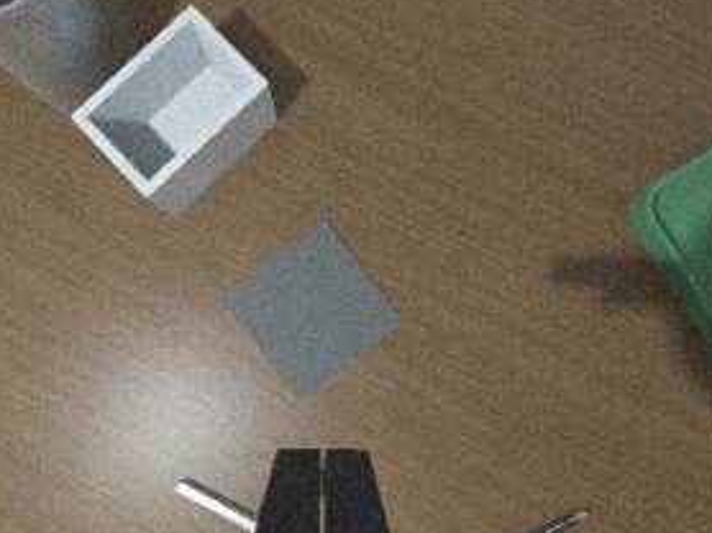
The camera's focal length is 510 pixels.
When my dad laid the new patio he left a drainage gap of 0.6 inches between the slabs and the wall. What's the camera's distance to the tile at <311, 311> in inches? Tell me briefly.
Estimated at 13.1 inches.
